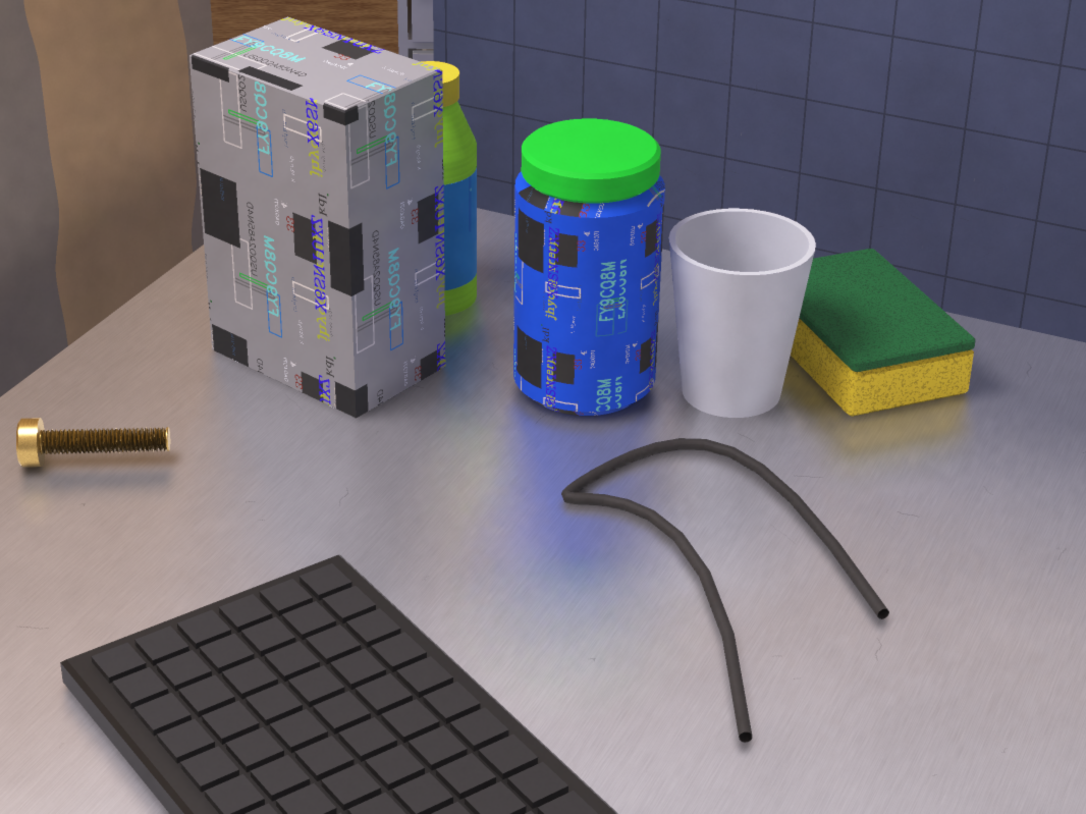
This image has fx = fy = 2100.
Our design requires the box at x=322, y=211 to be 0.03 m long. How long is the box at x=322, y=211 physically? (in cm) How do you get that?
Depth ≈ 101.6 cm
Endpoints: (315, 26), (319, 399)
Size in pixels = √((319 - 315)² + (399 - 26)²) = 373 px
Physical size = depth · size in pixels / focal length = 101.6 · 373 / 2100 = 18.0 cm
